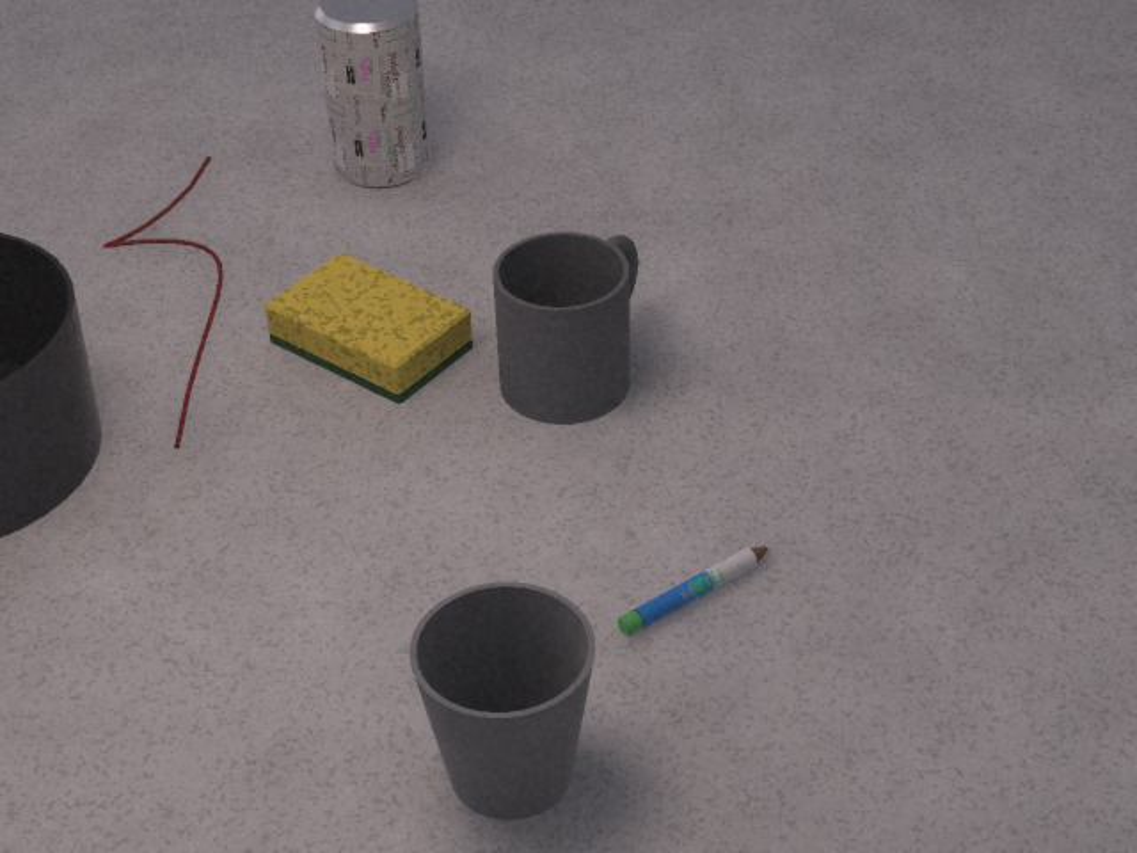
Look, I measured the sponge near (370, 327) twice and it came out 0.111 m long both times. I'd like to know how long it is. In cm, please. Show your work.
True size ≈ 11.1 cm (your figure)
So the length is 11.1 cm.
